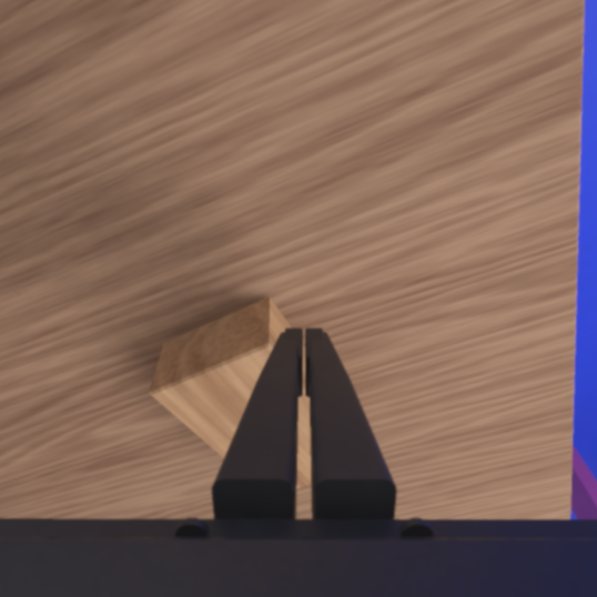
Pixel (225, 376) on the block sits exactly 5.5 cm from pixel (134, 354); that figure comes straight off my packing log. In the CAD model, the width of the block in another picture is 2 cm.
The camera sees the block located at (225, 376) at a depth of 15.1 cm.
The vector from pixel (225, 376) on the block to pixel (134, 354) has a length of 5.5 cm.
